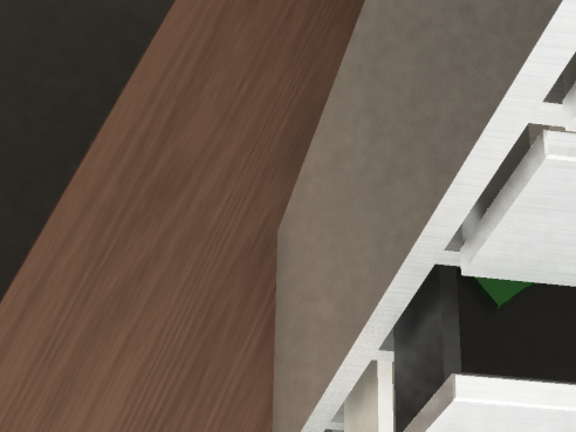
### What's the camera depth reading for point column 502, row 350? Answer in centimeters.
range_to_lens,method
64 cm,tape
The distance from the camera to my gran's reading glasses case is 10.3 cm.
64 cm

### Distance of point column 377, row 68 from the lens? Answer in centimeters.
approx. 63.4 cm

